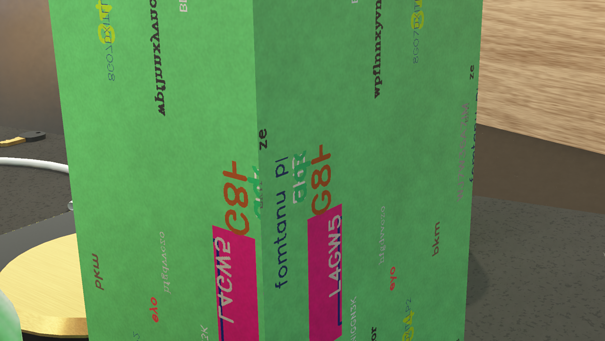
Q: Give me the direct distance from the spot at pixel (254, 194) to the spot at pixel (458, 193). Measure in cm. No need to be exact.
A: 9
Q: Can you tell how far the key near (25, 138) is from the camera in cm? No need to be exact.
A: 57
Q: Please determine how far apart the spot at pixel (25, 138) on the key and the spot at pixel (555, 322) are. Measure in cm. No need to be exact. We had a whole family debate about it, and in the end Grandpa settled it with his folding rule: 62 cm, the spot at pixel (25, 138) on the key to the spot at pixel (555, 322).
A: 62
